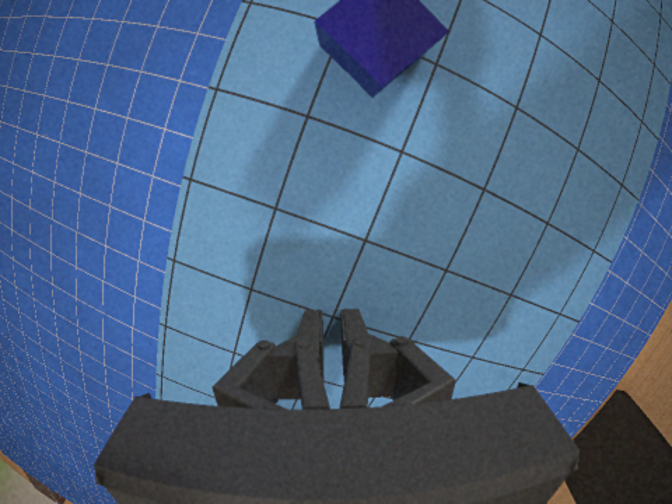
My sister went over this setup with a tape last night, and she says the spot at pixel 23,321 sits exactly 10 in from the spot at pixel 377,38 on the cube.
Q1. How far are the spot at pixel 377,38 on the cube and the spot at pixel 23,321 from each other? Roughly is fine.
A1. 10 in

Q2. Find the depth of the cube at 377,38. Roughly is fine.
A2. 3 in

